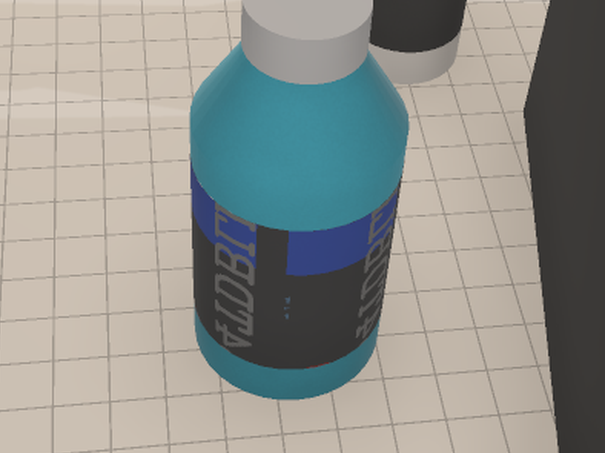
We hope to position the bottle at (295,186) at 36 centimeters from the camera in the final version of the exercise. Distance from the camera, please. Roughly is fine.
29 centimeters

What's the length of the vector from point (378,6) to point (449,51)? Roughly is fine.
4 centimeters

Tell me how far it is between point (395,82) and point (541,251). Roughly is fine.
9 centimeters

